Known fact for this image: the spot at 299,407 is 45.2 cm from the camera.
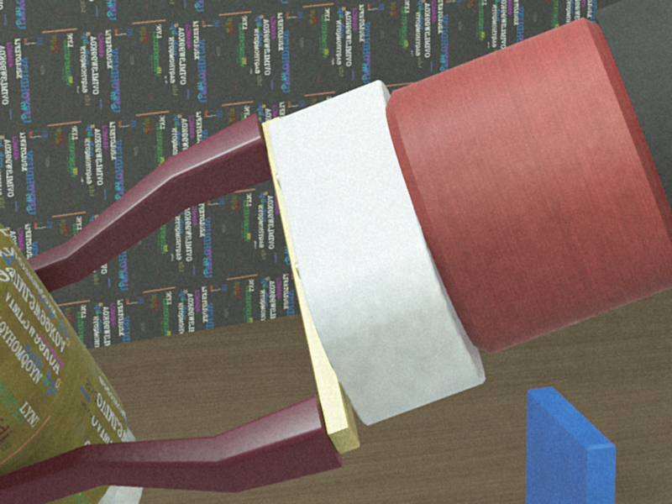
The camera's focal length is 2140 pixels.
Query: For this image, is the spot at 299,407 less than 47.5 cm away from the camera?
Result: Yes.
